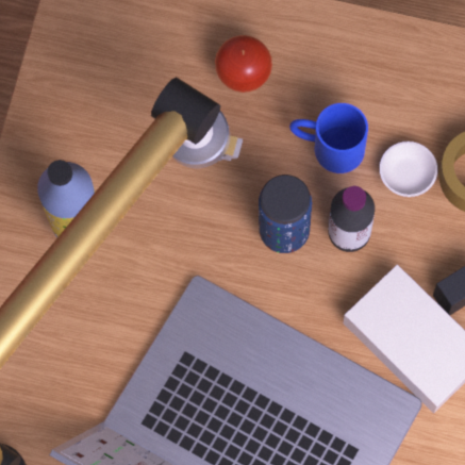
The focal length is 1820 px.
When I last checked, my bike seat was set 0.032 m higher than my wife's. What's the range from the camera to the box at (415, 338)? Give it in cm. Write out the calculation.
True size ≈ 10.5 cm
Edges: (386, 366), (443, 310)
Size in pixels = √((443 − 386)² + (366 − 310)²) = 80 px
Depth = focal length × true size ÷ size in pixels = 1820 × 10.5 ÷ 80 = 238.9 cm
